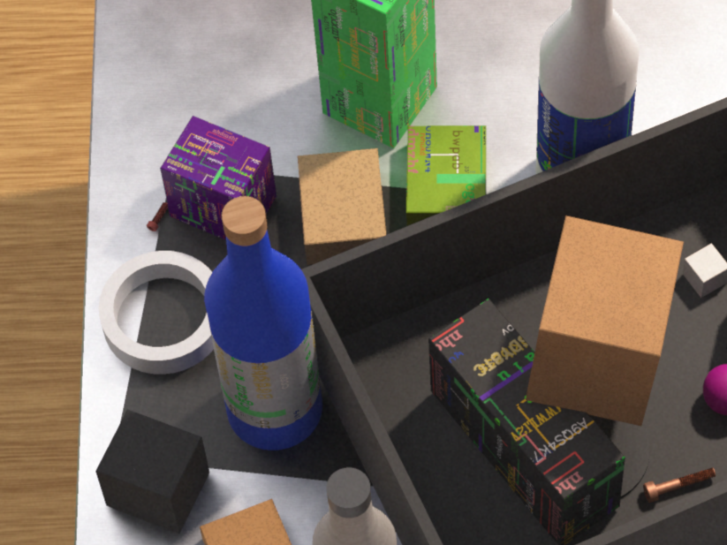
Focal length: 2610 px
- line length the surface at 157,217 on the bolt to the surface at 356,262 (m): 0.2
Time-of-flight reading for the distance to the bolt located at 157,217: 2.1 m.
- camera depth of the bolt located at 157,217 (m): 2.1
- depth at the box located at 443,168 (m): 2.1
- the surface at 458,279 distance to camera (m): 2
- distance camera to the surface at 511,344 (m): 1.9
